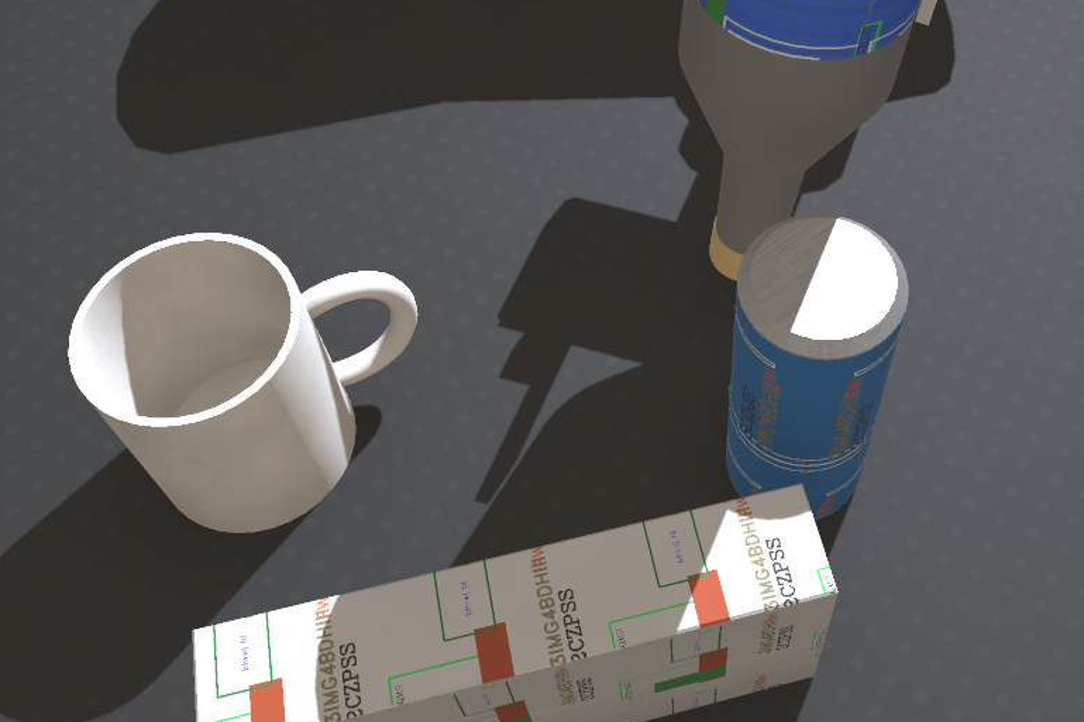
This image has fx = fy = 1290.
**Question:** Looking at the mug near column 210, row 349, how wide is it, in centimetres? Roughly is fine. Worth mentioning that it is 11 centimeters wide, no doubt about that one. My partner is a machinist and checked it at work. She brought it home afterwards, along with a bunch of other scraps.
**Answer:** 11 centimeters

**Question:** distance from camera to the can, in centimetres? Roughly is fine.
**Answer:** 39 centimeters

